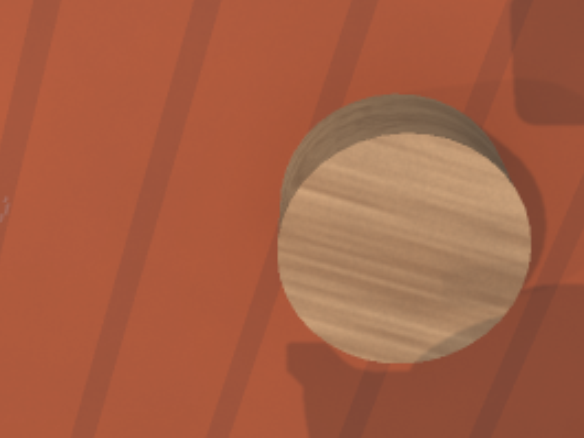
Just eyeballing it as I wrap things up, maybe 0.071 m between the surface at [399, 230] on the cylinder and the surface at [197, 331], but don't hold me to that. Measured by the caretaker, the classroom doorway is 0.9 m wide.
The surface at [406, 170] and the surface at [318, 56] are 0.031 m apart.
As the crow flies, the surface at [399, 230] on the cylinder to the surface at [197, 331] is 0.056 m.
